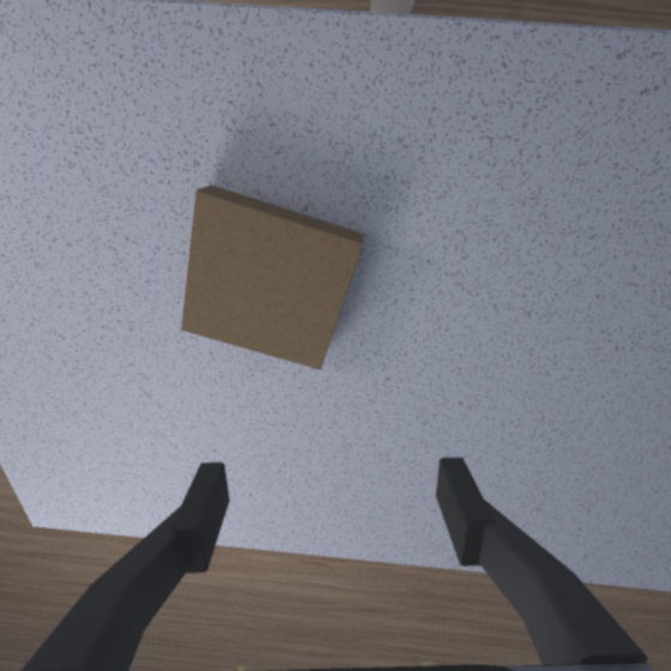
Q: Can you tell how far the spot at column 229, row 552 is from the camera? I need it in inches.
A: ~79 in
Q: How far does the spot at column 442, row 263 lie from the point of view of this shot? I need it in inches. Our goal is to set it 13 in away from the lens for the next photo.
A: ~12.9 in
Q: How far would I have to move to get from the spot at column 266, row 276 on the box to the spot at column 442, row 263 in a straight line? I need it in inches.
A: ~6 in
